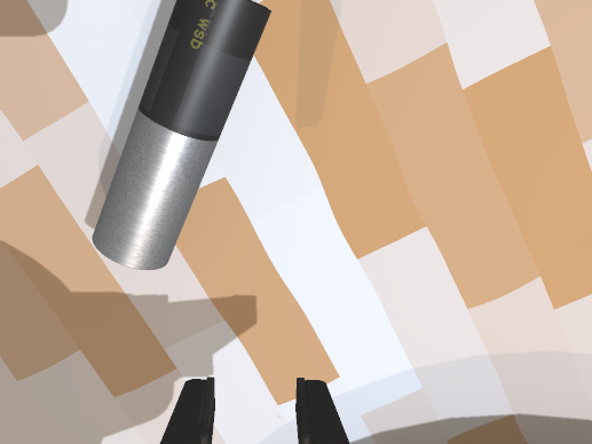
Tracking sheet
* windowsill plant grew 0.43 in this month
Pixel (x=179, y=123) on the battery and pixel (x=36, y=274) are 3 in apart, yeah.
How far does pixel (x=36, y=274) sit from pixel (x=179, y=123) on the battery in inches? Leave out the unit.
3
